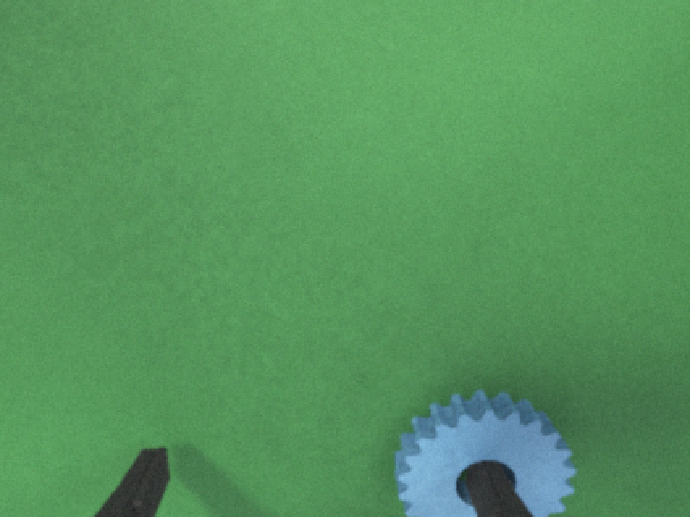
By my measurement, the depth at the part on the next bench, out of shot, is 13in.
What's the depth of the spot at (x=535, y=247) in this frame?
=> Around 4.1in
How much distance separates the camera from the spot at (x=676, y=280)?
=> Around 4.2in
